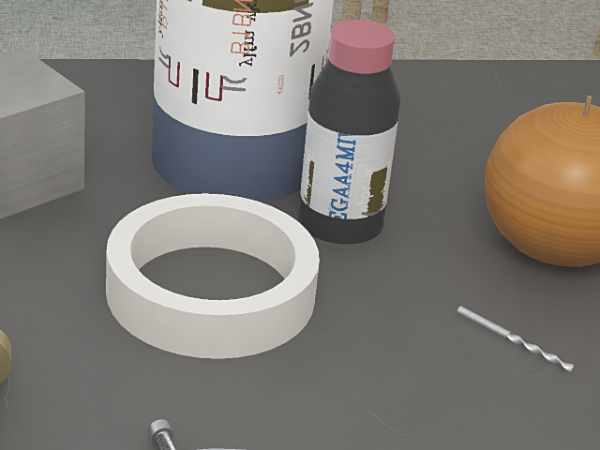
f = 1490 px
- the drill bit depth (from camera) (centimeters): 67.3
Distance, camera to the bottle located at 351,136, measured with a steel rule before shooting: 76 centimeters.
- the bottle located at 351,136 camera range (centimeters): 76
